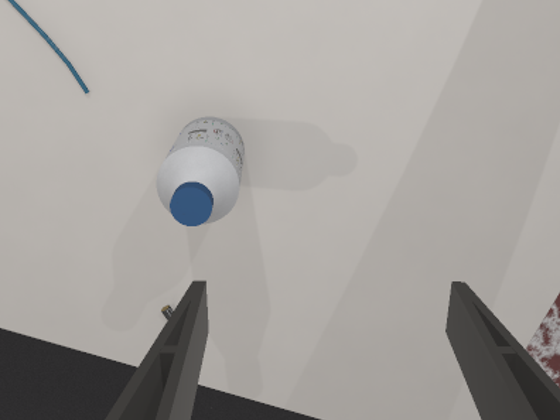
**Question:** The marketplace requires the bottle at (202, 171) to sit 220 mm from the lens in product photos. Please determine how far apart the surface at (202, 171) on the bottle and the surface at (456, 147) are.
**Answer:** 264 mm

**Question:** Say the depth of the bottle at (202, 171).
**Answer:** 445 mm

